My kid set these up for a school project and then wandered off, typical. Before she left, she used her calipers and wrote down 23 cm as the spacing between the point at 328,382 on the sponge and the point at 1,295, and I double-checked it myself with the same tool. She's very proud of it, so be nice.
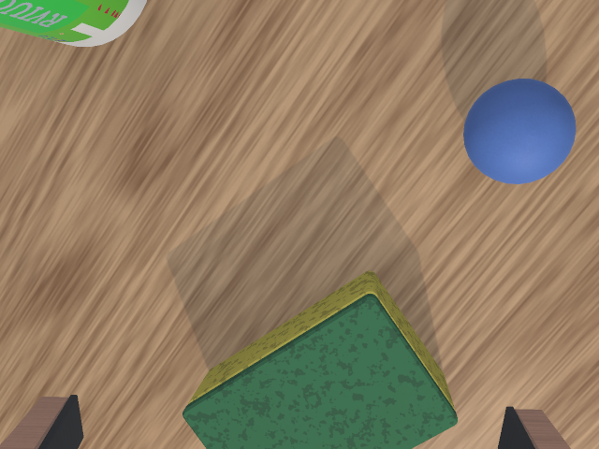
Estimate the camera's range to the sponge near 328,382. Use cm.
28.6 cm.
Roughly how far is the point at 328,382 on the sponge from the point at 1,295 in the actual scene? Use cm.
23 cm.
